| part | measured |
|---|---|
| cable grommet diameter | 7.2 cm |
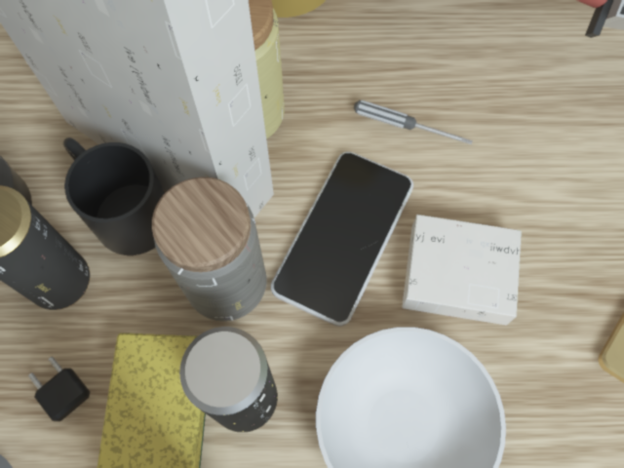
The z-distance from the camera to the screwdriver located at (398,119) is 59.9 cm.
